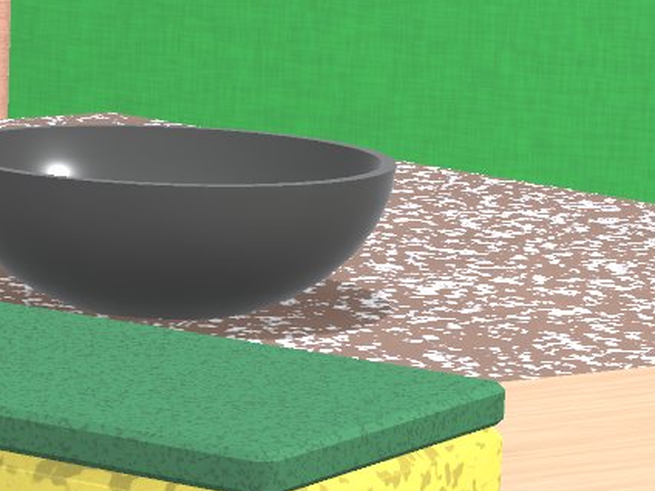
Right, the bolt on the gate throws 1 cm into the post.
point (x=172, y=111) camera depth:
353.4 cm.
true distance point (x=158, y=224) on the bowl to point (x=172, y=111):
291.5 cm.
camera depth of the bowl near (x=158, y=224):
62.5 cm.
